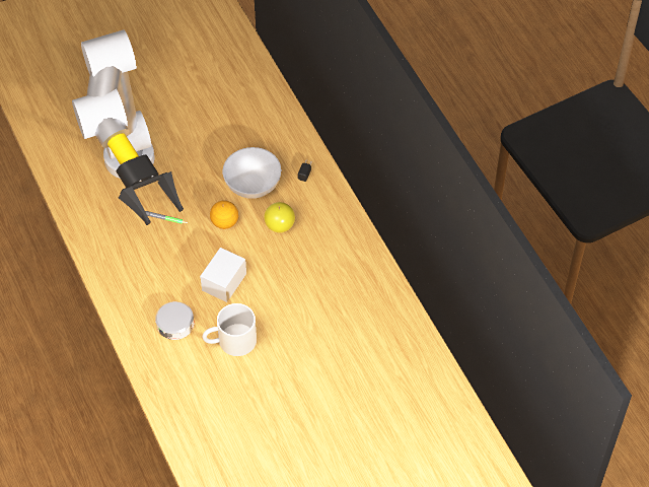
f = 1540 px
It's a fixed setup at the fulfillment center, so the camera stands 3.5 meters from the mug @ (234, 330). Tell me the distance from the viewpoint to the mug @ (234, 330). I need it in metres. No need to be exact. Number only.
3.5
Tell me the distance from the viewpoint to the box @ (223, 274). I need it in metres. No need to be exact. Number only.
3.5
